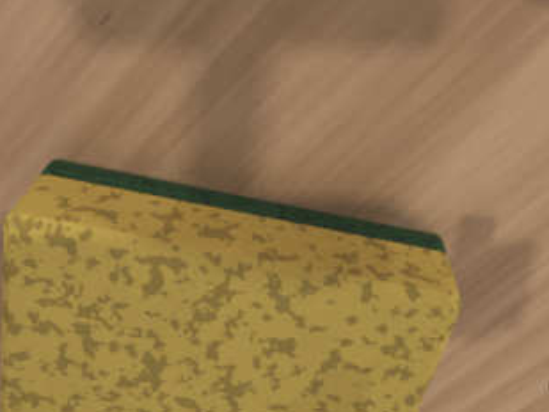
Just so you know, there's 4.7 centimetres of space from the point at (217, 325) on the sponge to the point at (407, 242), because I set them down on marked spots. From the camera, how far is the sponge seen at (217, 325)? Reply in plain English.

The z-distance from the camera to the sponge seen at (217, 325) is 13.9 centimetres.

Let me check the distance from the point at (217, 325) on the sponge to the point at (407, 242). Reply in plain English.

The Euclidean distance from the point at (217, 325) on the sponge to the point at (407, 242) measures 4.7 centimetres.

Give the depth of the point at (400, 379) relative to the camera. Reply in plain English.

The camera is separated from the point at (400, 379) by 14.4 centimetres.

